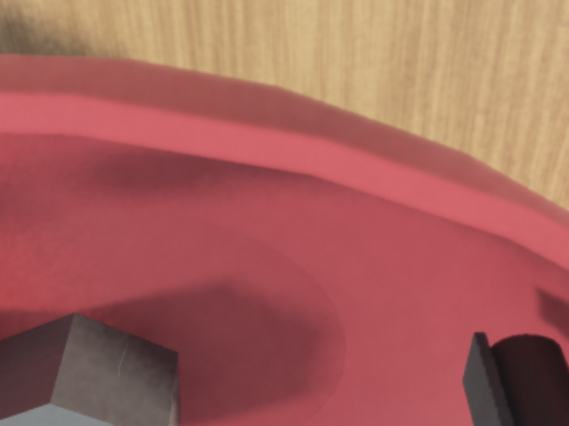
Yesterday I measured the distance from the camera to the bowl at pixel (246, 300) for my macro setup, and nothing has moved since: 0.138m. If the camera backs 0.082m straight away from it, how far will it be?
That comes to 0.22m.
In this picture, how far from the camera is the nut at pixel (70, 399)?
Relative to the camera, the nut at pixel (70, 399) sits at a depth of 0.127m.
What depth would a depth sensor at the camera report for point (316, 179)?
Along the camera's viewing axis, point (316, 179) is 0.109m out.
